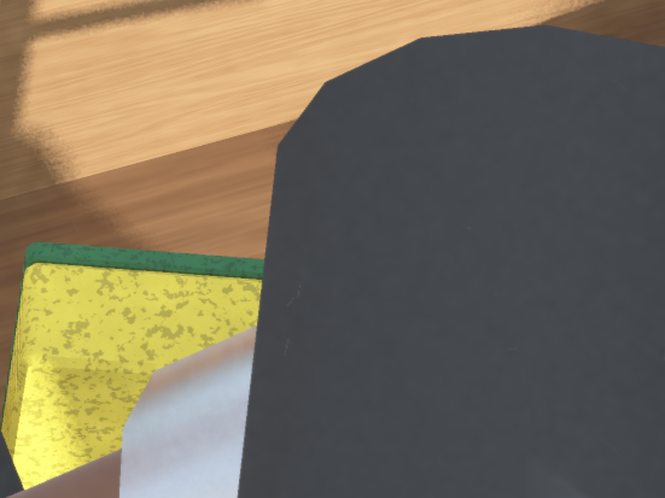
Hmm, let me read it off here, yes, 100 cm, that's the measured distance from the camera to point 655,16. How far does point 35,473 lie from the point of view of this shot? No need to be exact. about 68 cm
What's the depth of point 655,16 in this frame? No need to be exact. 100 cm
